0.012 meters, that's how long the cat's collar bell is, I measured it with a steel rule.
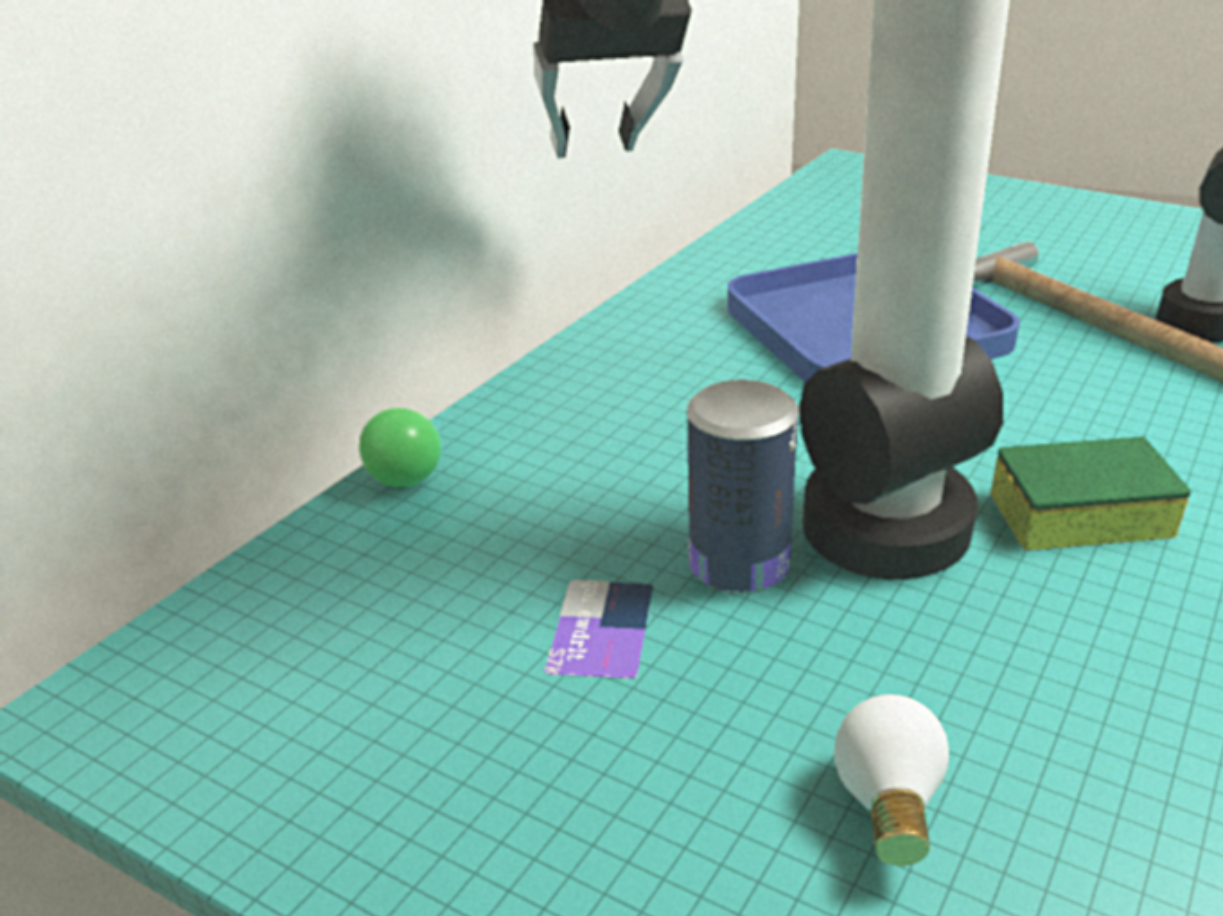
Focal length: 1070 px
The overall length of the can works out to 0.132 meters.
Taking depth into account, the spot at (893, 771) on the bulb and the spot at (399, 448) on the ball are 0.418 meters apart.
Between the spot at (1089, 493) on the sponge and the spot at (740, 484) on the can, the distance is 0.242 meters.
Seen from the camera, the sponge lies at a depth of 0.7 meters.
